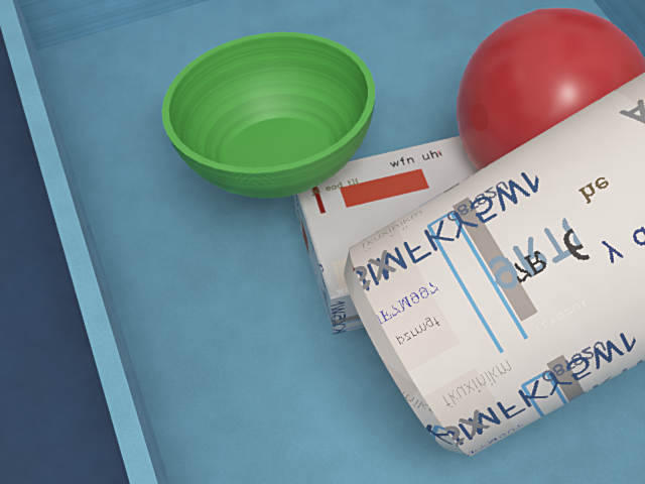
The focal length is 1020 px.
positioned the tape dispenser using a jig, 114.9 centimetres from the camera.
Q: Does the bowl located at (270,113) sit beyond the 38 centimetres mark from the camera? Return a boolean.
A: true
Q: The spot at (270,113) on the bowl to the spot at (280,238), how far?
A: 5.7 centimetres
